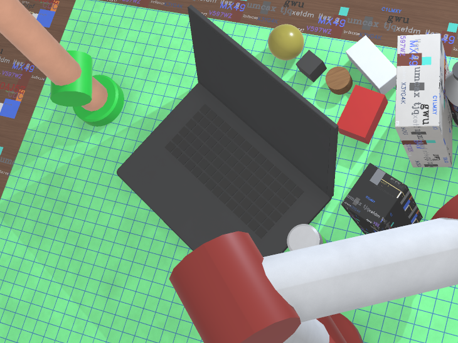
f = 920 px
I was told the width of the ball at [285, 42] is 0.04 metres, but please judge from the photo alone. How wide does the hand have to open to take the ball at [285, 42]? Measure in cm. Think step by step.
Depth ≈ 167.9 cm
Edge pixels: (268, 42), (303, 42)
Size in pixels = 303 − 268 = 35 px
Real size = depth × size in pixels / focal length = 167.9 × 35 / 920 = 6.4 cm
